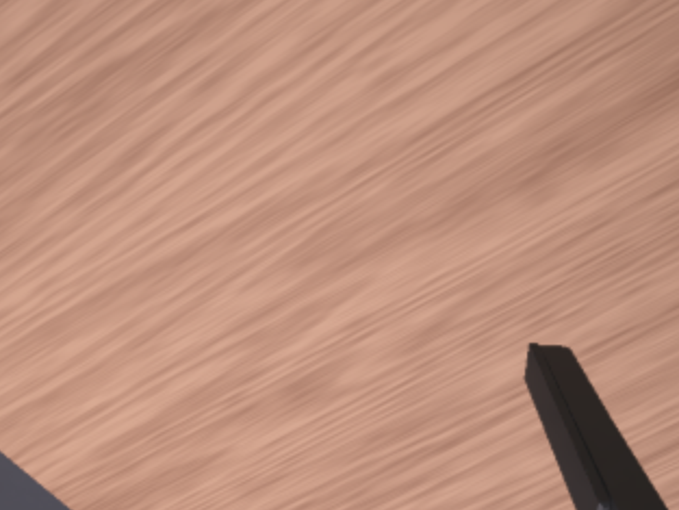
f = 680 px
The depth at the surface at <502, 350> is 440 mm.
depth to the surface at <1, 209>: 387 mm.
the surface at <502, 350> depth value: 440 mm.
